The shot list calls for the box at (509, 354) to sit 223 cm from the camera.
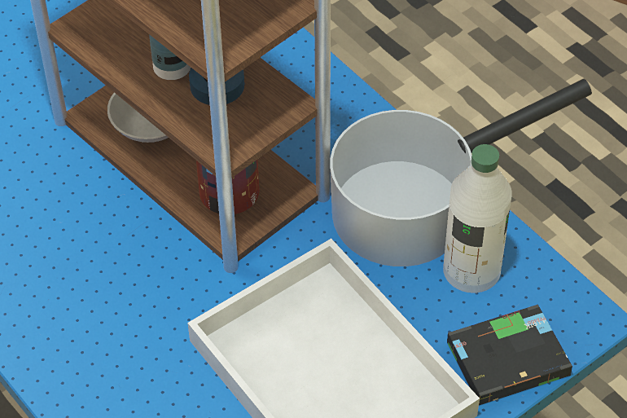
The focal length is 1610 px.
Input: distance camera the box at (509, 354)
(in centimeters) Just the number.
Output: 183
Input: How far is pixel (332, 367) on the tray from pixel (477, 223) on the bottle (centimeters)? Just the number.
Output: 23
